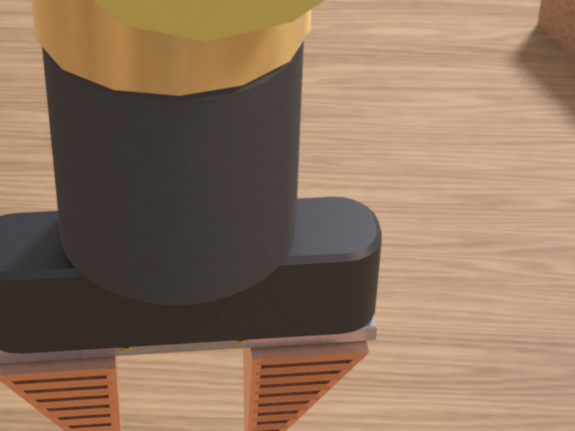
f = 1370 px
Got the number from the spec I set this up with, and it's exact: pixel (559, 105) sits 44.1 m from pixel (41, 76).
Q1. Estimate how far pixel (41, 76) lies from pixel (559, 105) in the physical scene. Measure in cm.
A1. 44.1 m can't be right. It looks like about 44.1 cm.

